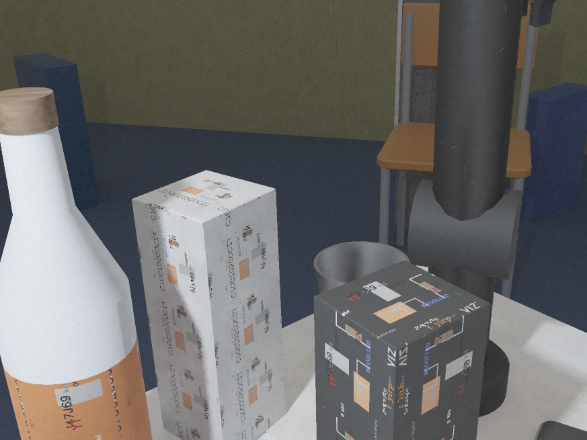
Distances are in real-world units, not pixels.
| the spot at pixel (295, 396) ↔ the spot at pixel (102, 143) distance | 338.1 cm |
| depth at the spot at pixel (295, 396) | 58.9 cm |
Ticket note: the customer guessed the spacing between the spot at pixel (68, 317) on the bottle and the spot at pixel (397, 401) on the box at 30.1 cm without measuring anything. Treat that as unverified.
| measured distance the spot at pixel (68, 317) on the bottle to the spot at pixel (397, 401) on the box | 17.9 cm |
